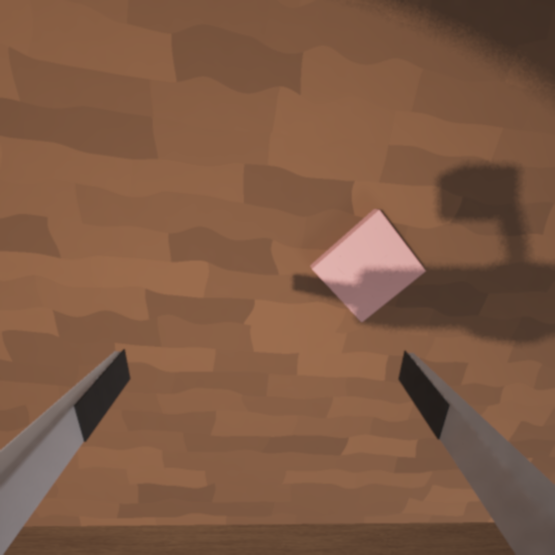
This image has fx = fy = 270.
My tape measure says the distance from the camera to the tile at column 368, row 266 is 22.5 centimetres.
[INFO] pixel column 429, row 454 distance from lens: 31.7 centimetres
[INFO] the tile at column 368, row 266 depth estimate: 22.5 centimetres
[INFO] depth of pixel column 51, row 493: 29.5 centimetres
